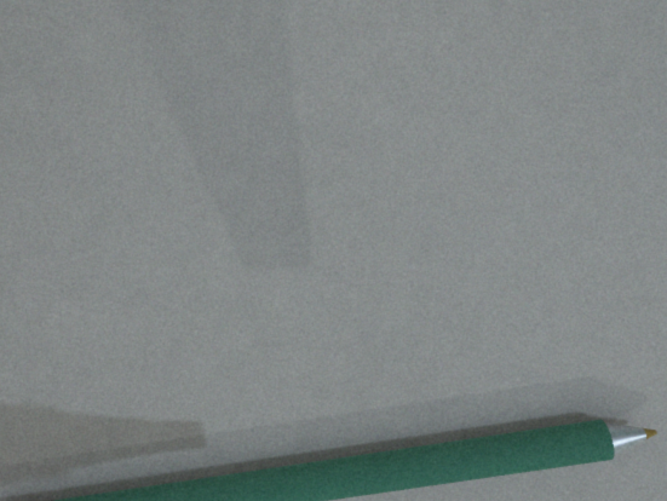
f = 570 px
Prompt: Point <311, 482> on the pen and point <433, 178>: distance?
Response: around 64mm

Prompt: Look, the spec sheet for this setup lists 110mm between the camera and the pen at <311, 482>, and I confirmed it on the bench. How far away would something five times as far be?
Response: 550mm

